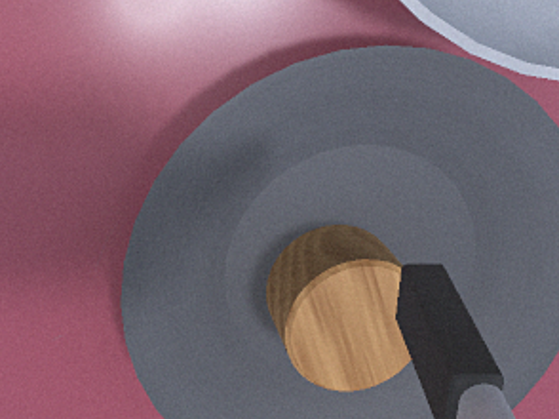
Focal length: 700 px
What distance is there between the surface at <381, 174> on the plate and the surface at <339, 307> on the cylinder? about 0.047 m
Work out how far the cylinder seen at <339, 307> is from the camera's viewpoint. about 0.218 m
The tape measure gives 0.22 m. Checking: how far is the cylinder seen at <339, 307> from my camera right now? 0.22 m
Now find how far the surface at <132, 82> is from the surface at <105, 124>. about 0.016 m
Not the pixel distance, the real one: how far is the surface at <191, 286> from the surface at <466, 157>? about 0.099 m
